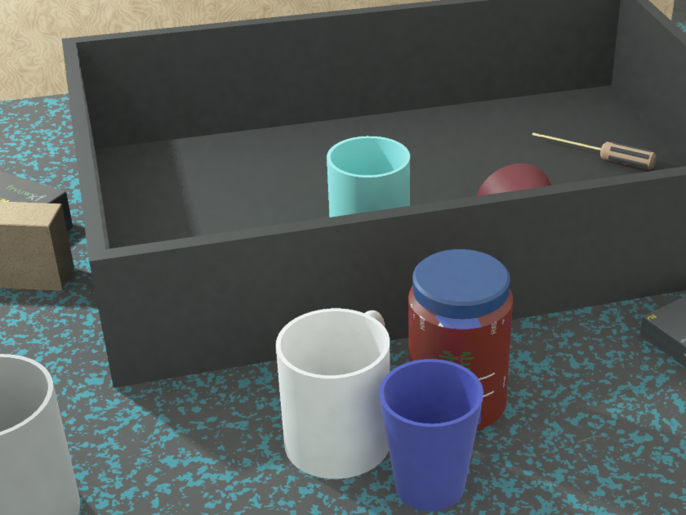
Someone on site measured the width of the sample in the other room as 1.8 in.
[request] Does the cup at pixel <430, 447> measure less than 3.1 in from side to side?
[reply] yes
